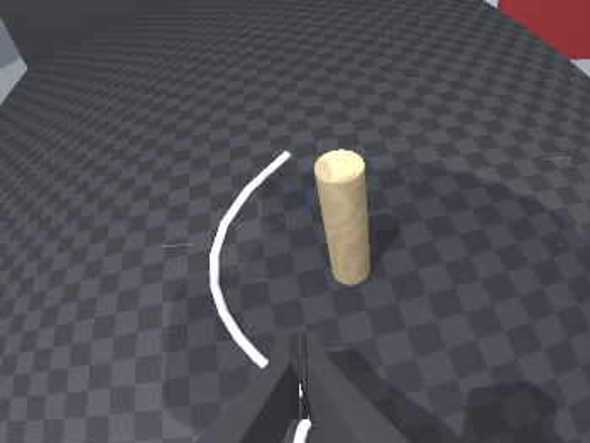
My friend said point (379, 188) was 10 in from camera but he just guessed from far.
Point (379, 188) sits 11 in from the camera.
